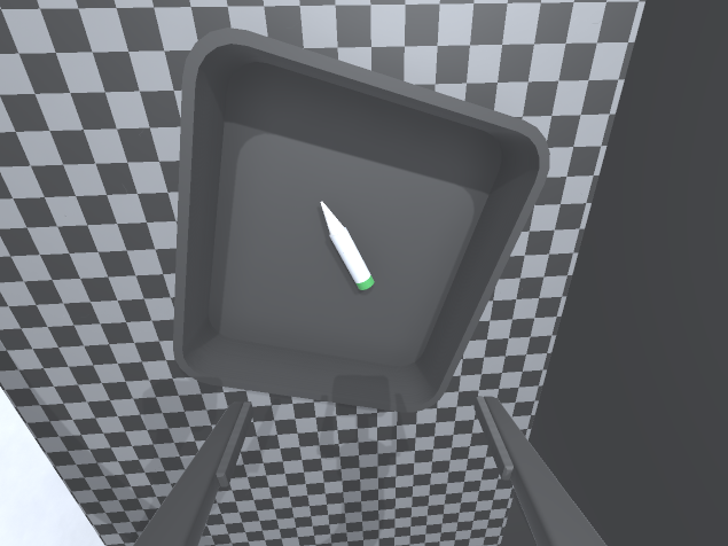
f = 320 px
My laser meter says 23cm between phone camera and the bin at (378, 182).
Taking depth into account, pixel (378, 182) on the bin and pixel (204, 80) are 12cm apart.
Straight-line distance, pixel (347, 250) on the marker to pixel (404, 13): 15cm.
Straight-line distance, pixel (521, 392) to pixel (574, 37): 30cm.
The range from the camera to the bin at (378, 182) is 23cm.
